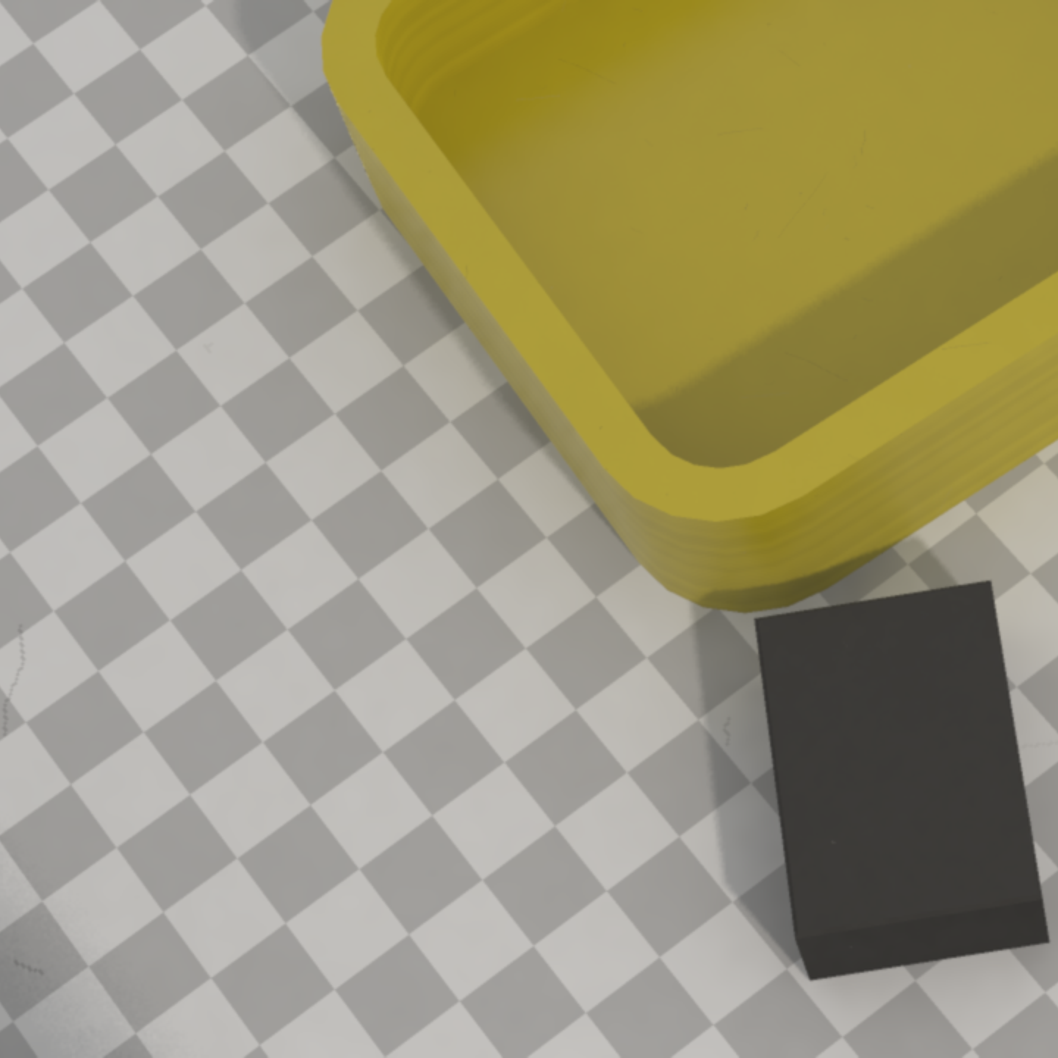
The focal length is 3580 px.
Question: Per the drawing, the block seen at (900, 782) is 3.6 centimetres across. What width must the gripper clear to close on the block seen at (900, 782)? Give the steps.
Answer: True size ≈ 3.6 cm (as stated)
So the width is 3.6 cm.
